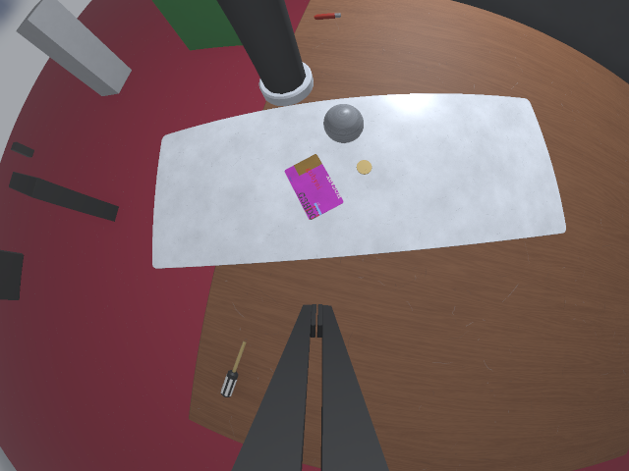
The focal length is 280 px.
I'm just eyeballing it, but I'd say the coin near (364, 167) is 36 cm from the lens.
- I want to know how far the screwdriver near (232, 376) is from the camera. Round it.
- 35 cm
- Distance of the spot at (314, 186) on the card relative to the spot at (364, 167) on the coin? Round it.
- 8 cm
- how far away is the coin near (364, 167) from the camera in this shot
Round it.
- 38 cm
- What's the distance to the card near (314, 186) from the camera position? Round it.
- 39 cm
